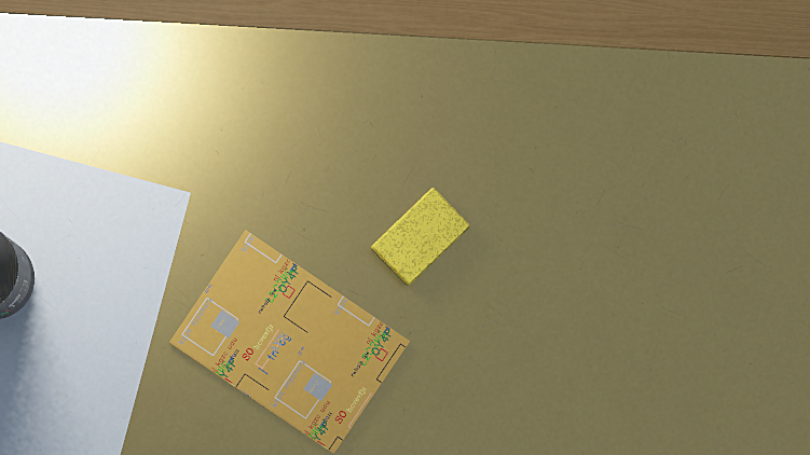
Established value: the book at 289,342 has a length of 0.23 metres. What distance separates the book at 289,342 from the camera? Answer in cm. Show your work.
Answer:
Physical span = 23.0 cm (as stated)
Edges: (207, 286), (371, 397)
Span in the image = √((371 − 207)² + (397 − 286)²) = 198 px
Focal length ≈ 1780 px
Depth = focal length × physical span / span in the image = 1780 × 23.0 / 198 = 206.8 cm
